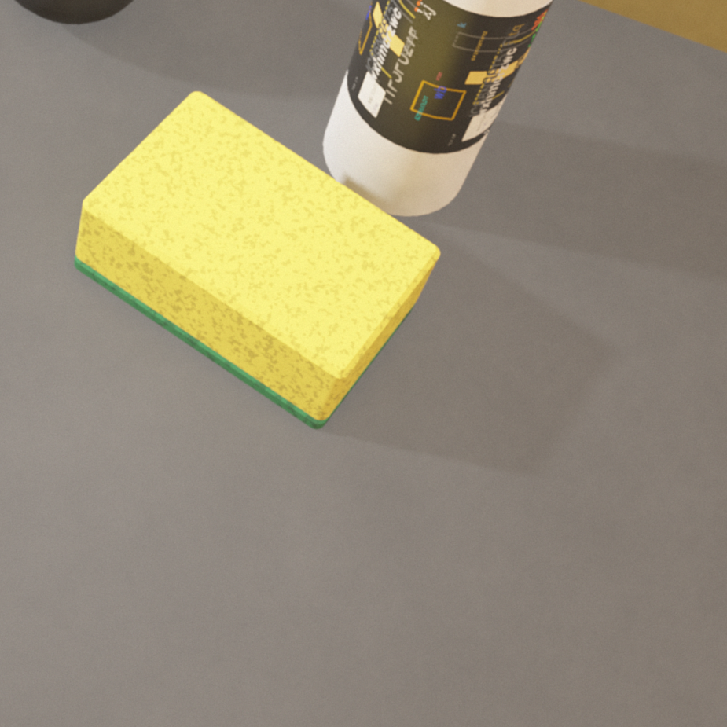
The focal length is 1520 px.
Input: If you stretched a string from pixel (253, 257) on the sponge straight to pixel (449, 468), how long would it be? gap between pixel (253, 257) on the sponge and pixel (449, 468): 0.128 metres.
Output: 0.128 metres
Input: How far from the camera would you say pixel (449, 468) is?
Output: around 0.675 metres
